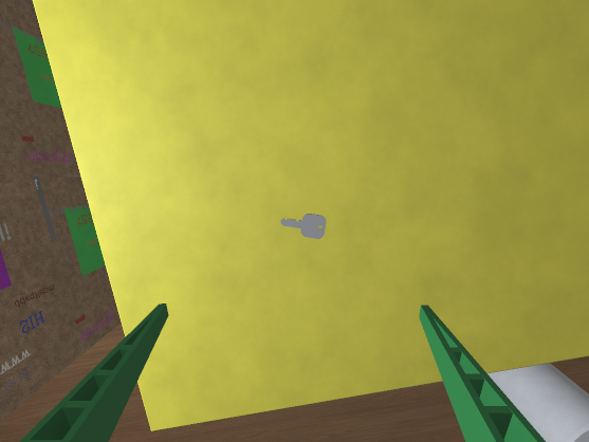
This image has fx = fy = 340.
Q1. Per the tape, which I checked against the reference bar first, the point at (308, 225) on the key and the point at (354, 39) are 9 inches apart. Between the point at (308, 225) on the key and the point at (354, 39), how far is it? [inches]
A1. 9

